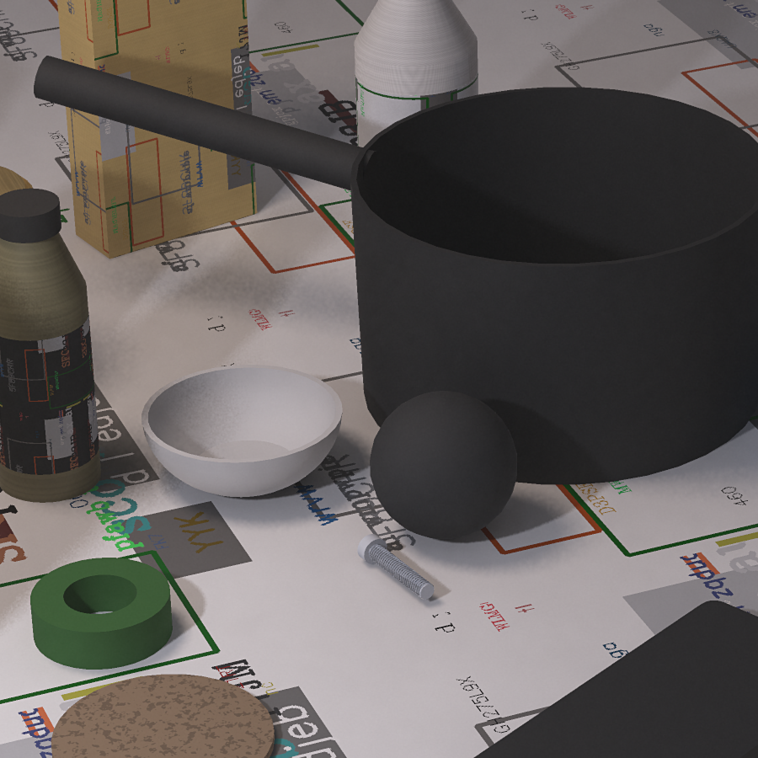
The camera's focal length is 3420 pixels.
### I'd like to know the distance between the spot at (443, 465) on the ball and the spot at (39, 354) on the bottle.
Close to 0.19 m.

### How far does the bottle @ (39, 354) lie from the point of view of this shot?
The camera is 1.55 m from the bottle @ (39, 354).

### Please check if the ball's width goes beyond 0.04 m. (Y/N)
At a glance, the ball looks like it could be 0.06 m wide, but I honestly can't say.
Y

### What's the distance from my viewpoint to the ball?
Close to 1.51 m.

